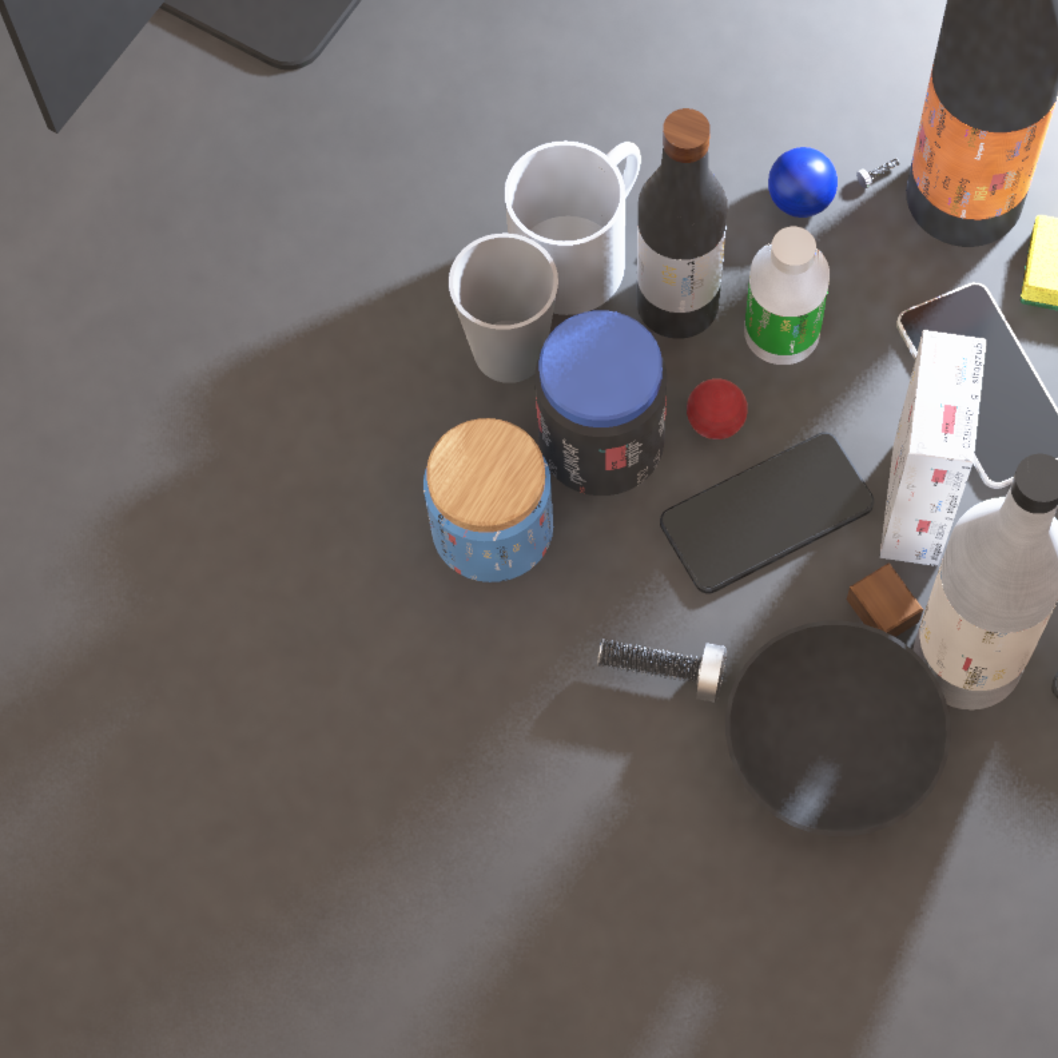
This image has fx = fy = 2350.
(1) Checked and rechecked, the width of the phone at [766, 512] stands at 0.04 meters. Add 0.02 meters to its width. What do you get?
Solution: 0.06 meters
